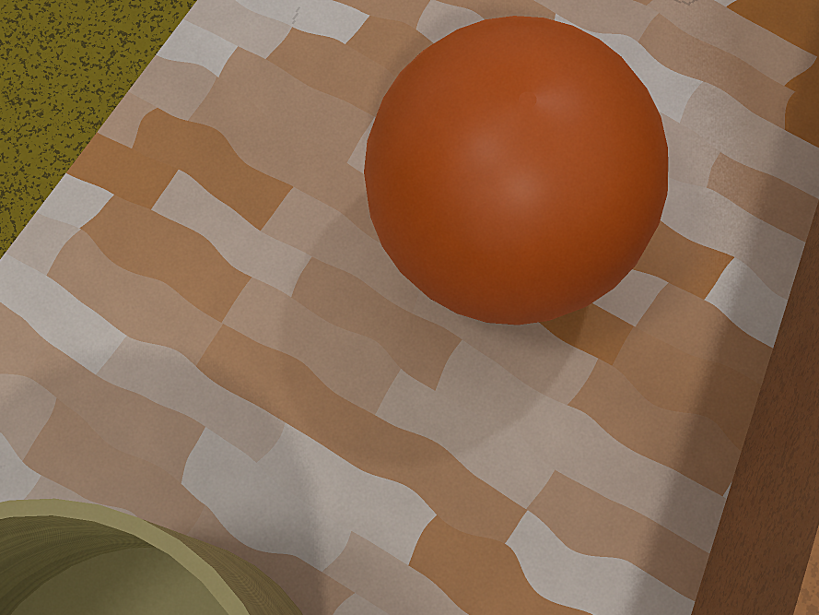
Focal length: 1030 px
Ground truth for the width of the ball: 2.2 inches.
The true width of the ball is 2.2 inches.
